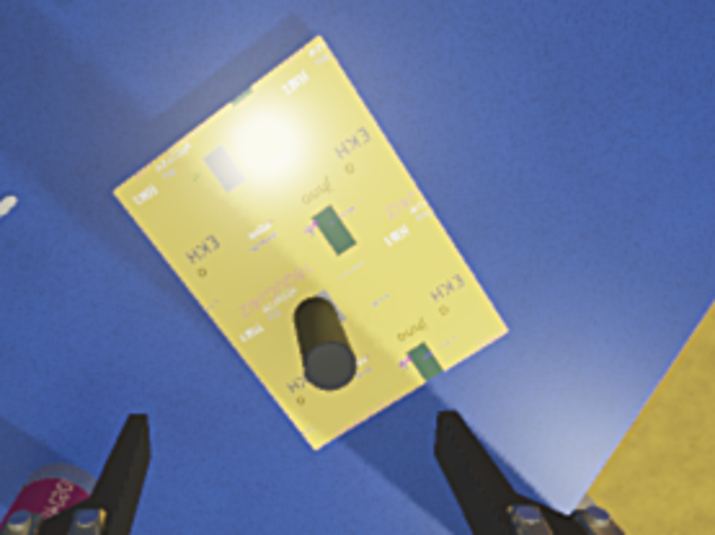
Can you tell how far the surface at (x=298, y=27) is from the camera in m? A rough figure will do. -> 0.28 m
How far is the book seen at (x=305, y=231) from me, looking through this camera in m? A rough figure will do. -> 0.3 m
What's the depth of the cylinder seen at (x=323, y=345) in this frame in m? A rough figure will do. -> 0.25 m
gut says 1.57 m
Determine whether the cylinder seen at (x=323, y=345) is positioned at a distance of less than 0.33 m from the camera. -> yes
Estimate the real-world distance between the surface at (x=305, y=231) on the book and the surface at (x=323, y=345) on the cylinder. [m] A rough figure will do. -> 0.07 m
